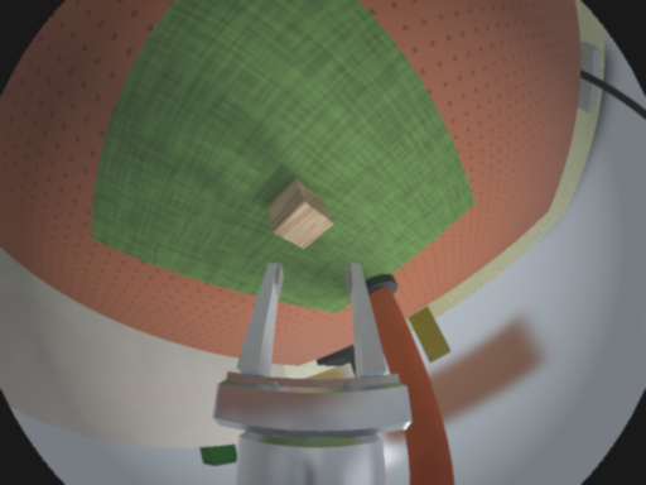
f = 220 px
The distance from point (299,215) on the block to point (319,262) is 131mm.
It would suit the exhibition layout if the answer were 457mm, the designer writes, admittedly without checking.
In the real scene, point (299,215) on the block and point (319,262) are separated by 131mm, point to point.
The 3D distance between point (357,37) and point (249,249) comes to 244mm.
